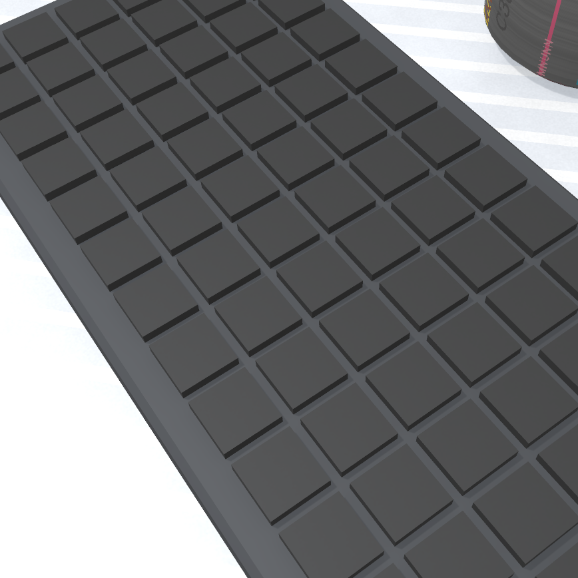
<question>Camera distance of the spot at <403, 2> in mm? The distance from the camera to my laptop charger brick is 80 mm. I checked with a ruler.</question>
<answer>~300 mm</answer>
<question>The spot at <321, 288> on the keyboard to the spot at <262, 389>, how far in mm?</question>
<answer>~31 mm</answer>
